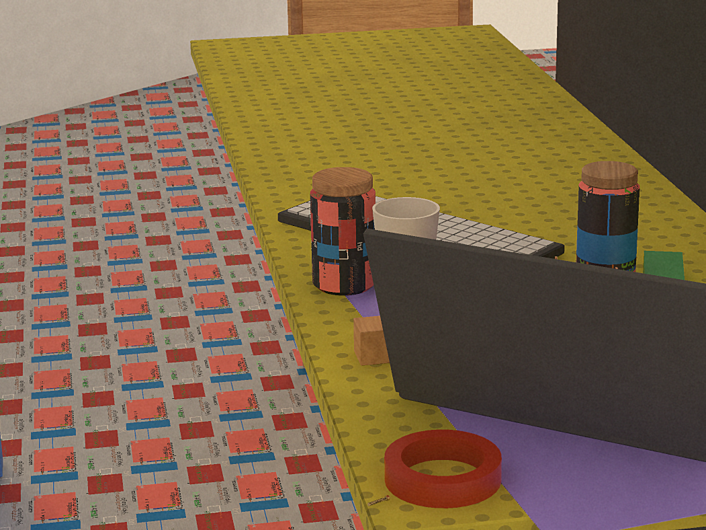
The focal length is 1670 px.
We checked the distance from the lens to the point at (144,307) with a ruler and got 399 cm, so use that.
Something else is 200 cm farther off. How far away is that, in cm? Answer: Going by the figure you gave, it's 599 cm.
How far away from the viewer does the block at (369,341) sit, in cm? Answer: That's 174 cm.
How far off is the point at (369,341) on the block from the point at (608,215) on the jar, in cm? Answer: 32 cm
